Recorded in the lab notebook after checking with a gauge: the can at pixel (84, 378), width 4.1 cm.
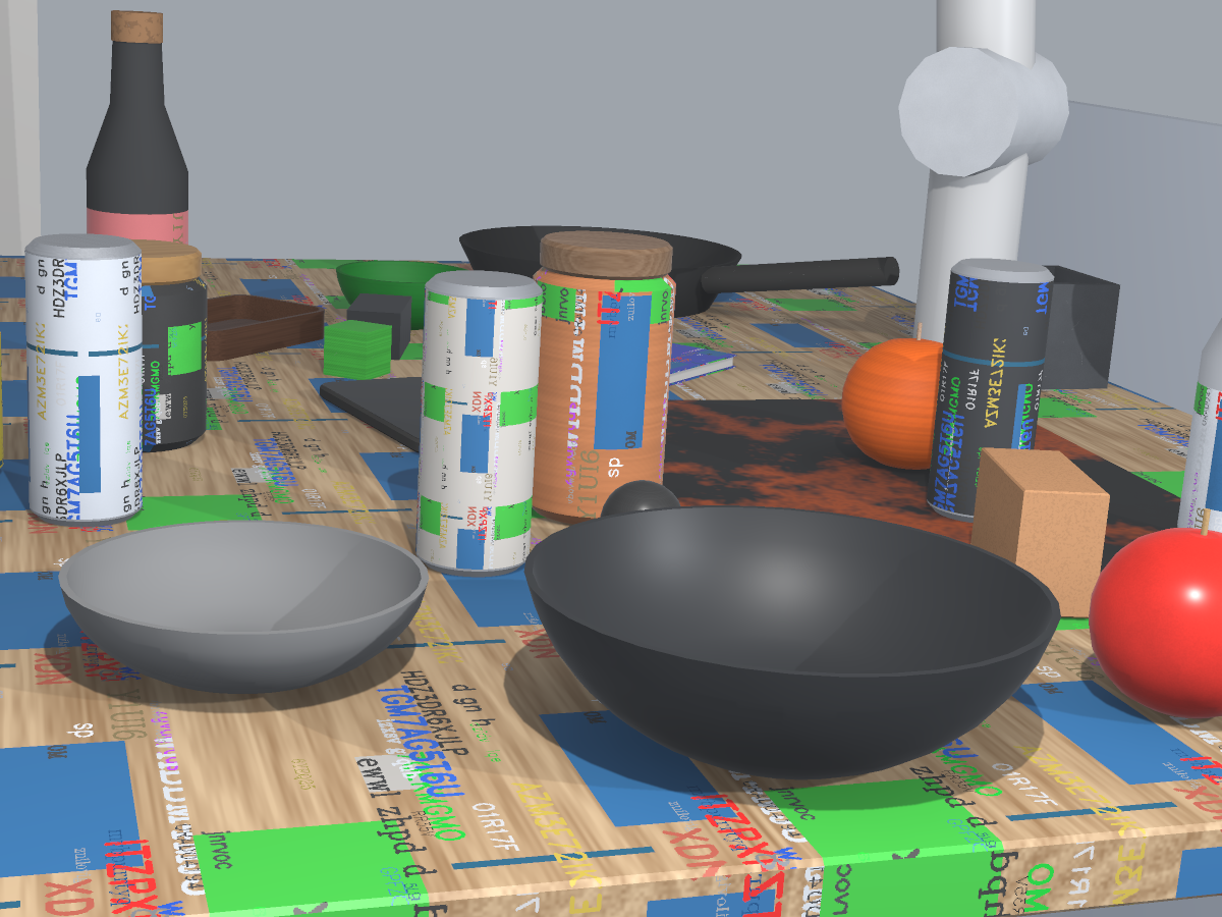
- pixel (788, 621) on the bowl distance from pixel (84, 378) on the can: 28 cm
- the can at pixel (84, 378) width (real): 4.1 cm
